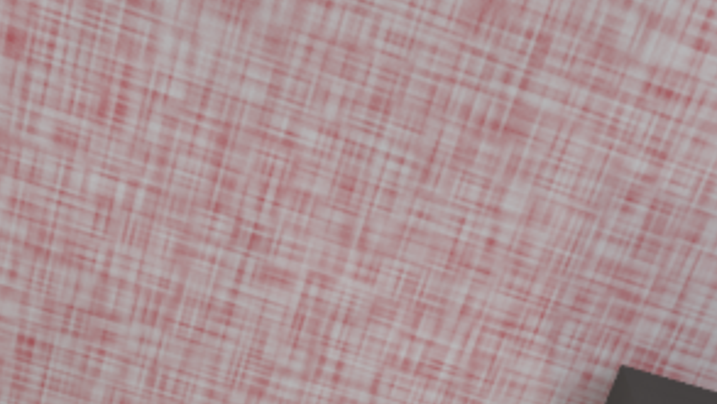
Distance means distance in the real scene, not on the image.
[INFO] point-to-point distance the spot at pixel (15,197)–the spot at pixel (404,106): 14.2 centimetres
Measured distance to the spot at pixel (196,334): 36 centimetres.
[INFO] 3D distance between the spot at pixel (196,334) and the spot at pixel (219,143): 7.4 centimetres
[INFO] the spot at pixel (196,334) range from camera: 36 centimetres
